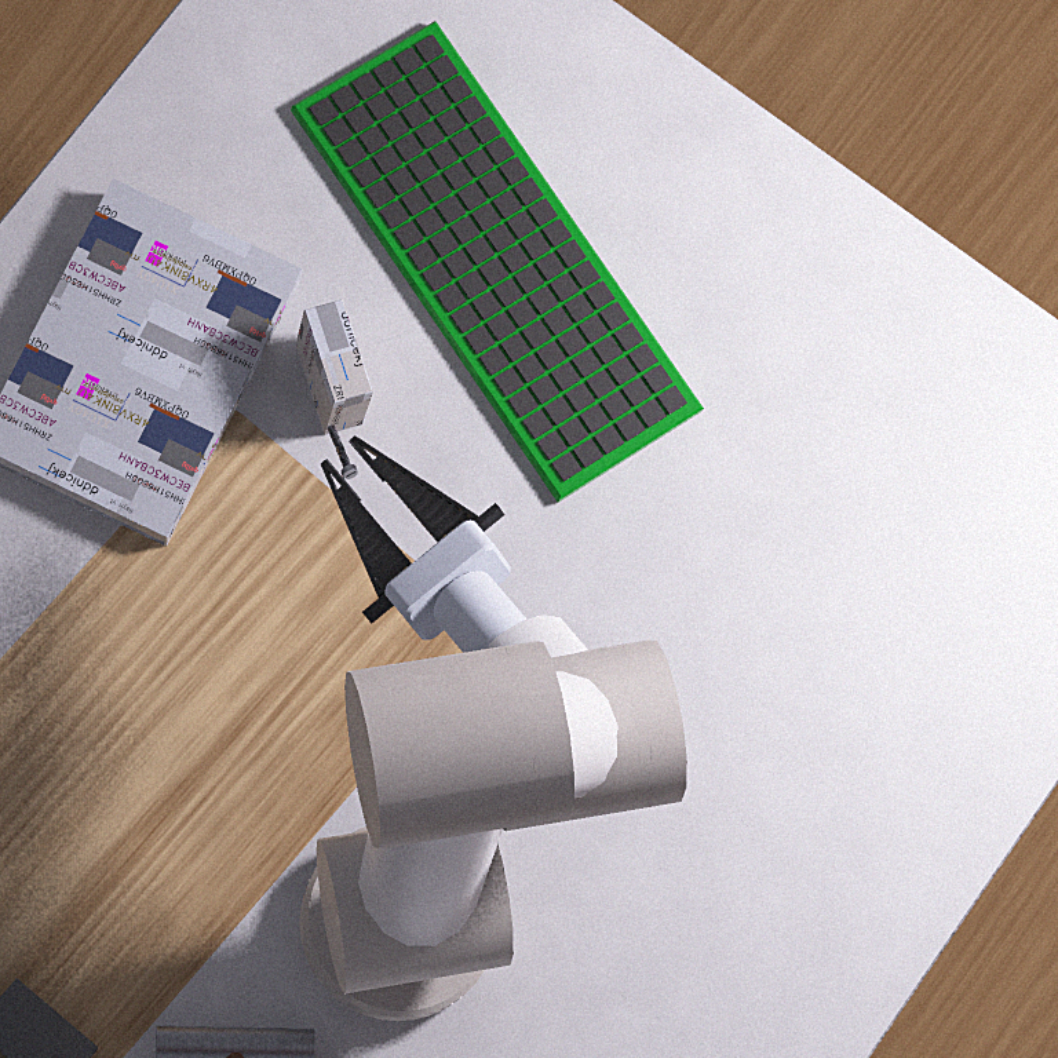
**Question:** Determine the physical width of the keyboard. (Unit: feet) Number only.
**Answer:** 0.4

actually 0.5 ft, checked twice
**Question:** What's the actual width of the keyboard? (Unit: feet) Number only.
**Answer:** 0.5

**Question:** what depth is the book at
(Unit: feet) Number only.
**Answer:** 9.5

